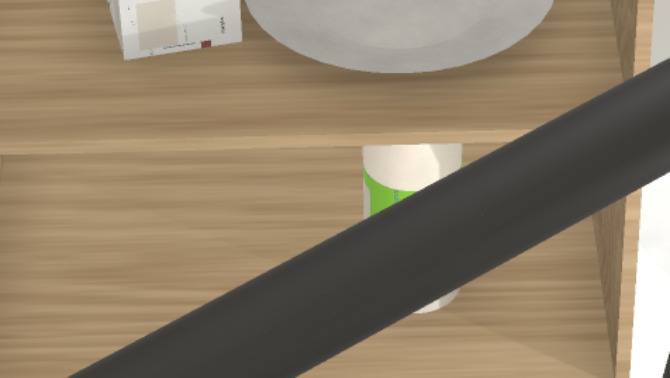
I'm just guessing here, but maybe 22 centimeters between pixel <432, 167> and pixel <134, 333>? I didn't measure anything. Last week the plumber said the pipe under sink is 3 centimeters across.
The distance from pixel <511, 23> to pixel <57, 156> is 38 centimeters.
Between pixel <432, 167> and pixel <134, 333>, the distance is 21 centimeters.
